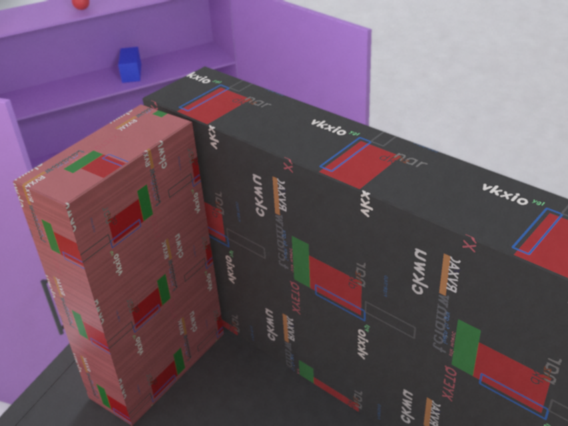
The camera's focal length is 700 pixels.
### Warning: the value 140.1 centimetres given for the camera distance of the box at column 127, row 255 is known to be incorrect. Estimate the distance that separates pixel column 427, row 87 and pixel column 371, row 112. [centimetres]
I'd say 37.2 cm.

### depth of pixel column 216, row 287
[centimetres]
Roughly 46.5 cm from the viewpoint.

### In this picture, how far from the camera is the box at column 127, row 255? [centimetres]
Roughly 38.1 cm from the viewpoint.

